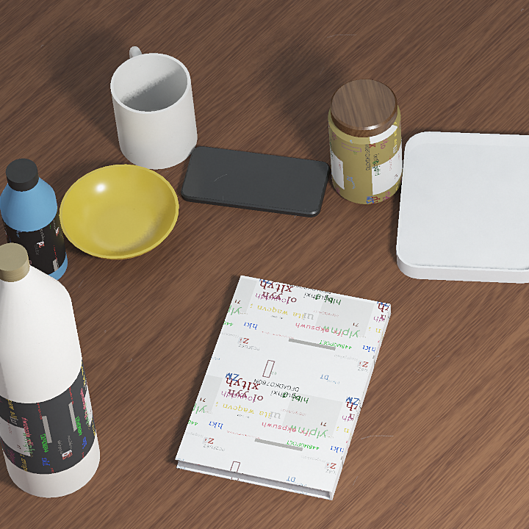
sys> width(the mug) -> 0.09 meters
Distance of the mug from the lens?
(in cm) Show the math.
Real size ~ 9.0 cm (from the question)
Endpoints: (115, 111), (193, 102)
Apparent size = sqrt((193 - 115)**2 + (111 - 102)**2) = 79 px
Focal length ~ 2820 px
Distance = focal length * real size / apparent size = 2820 * 9.0 / 79 = 321.3 cm
